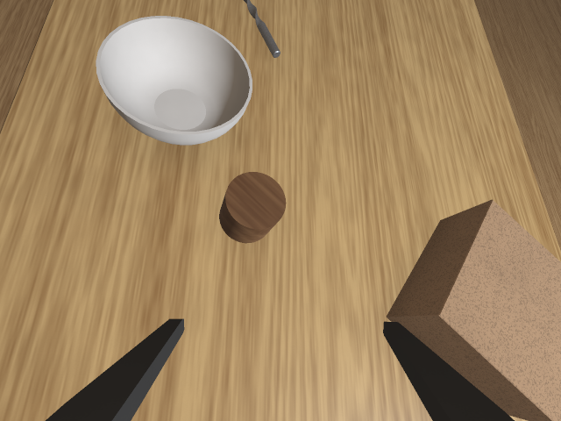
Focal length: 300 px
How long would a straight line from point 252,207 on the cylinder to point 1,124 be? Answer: 1.121 metres
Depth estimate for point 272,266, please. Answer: 0.304 metres
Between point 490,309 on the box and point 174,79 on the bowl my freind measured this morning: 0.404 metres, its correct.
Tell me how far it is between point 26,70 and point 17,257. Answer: 0.193 metres
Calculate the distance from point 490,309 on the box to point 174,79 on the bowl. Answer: 0.404 metres
